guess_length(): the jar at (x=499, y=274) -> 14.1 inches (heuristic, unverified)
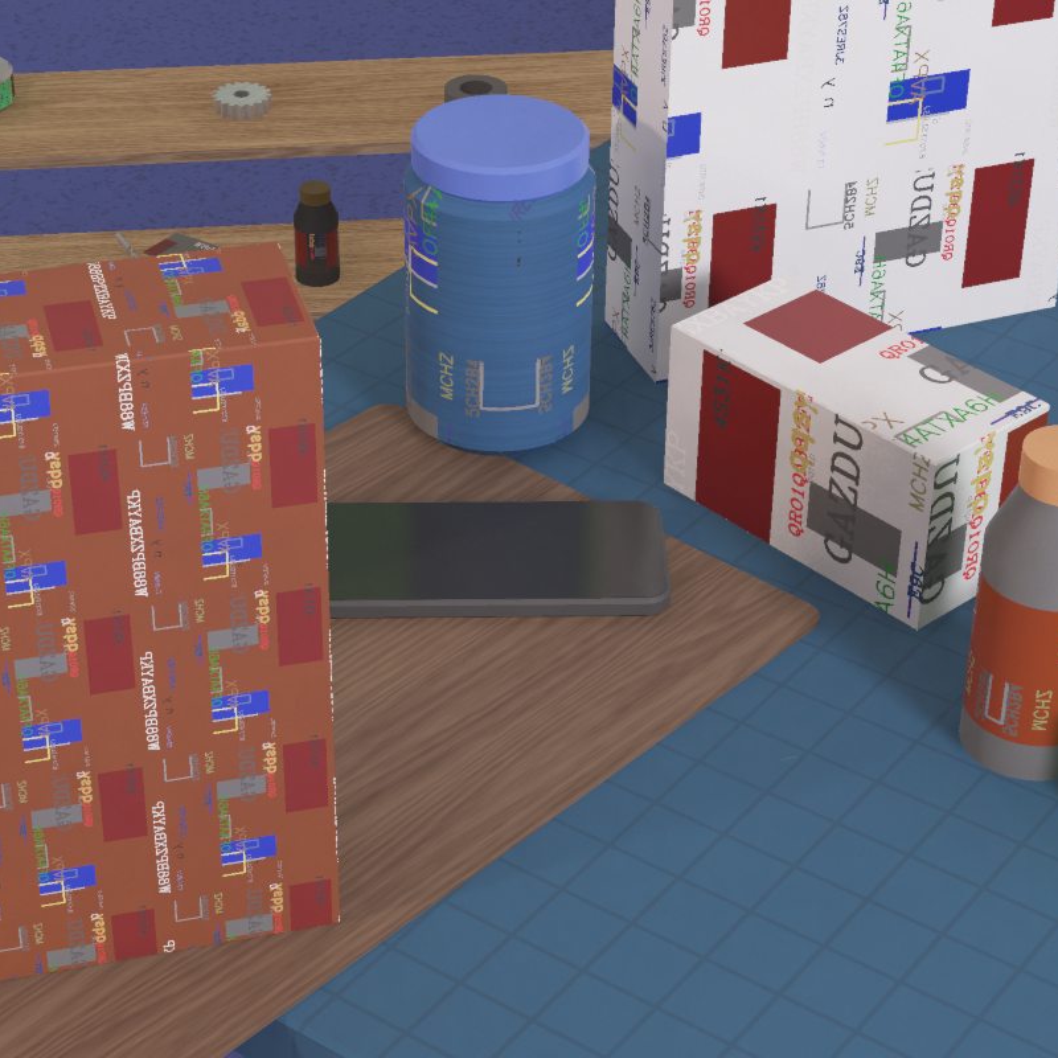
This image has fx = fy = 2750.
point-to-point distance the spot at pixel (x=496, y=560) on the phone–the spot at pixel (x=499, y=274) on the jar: 4.4 inches
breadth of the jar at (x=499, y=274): 2.9 inches
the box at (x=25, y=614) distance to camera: 30.8 inches
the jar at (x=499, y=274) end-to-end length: 5.6 inches
